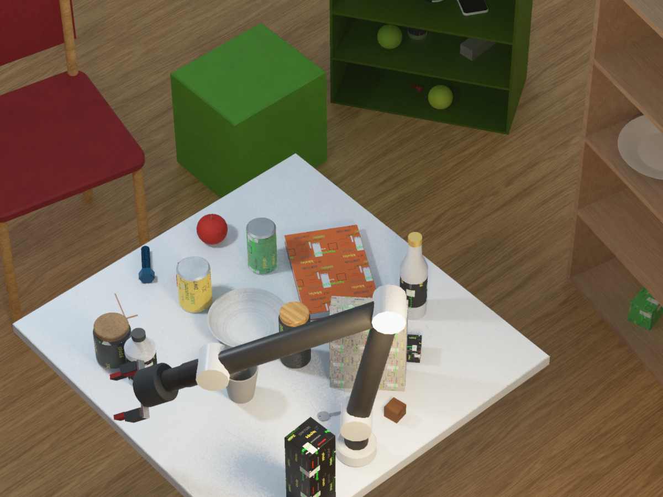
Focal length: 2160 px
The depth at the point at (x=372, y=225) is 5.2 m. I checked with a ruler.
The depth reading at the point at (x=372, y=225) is 5.2 m.
